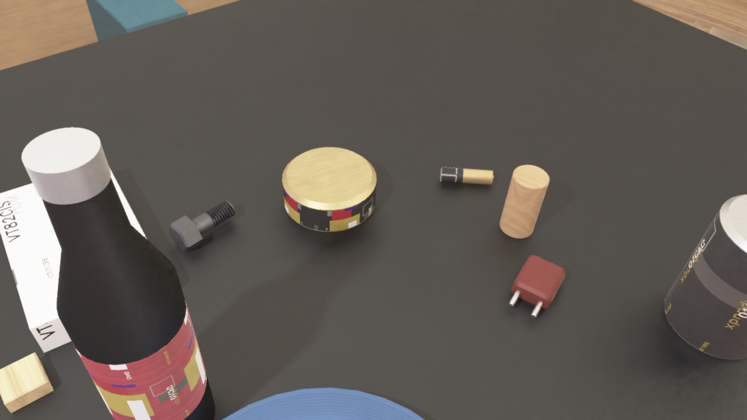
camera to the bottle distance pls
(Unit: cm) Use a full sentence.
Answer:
Seen from the camera, the bottle lies at a depth of 28.3 cm.
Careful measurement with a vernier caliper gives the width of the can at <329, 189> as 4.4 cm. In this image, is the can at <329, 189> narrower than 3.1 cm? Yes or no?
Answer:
No.
